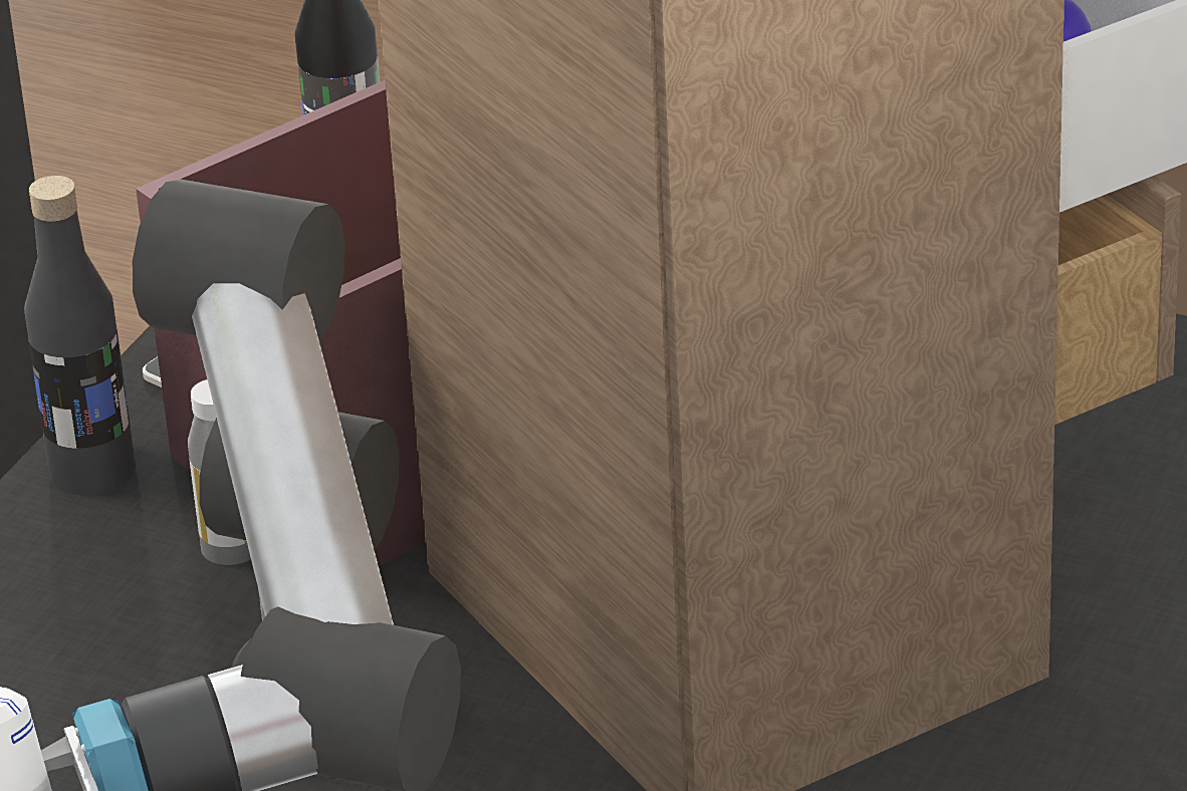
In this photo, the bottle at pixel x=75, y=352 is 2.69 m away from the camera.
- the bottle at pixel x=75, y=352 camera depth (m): 2.69
